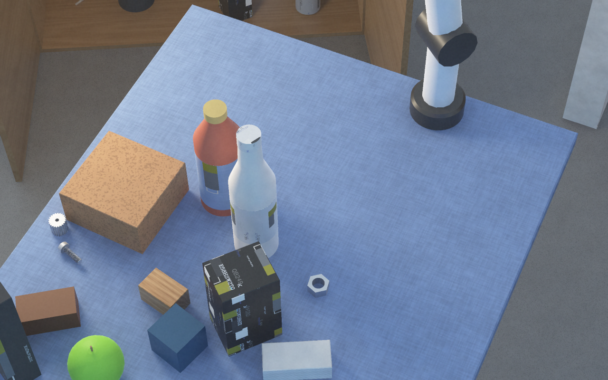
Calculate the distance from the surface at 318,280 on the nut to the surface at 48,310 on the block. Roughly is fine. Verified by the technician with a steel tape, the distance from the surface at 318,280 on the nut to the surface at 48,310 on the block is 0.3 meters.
0.3 meters
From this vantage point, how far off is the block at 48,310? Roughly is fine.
1.3 meters
